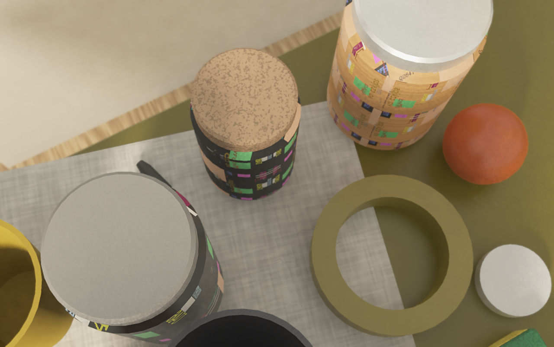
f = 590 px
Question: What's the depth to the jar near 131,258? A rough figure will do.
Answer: 27 centimeters

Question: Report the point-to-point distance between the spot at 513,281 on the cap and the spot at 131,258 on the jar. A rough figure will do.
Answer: 27 centimeters

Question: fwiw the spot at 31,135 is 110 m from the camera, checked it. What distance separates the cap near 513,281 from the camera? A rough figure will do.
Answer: 40 centimeters

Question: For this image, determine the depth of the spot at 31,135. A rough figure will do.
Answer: I think there's been a mix-up: it looks like 107 centimeters, not 110 m.

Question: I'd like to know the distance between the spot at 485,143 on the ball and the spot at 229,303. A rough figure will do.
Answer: 20 centimeters

